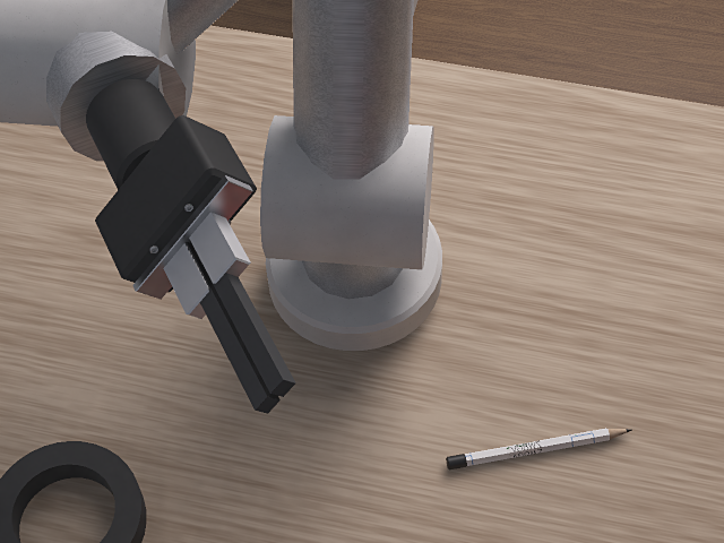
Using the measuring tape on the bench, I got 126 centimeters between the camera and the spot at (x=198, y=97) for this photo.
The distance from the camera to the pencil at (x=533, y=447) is 105 centimeters.
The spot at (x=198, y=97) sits 126 centimeters from the camera.
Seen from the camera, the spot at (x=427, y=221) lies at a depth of 106 centimeters.
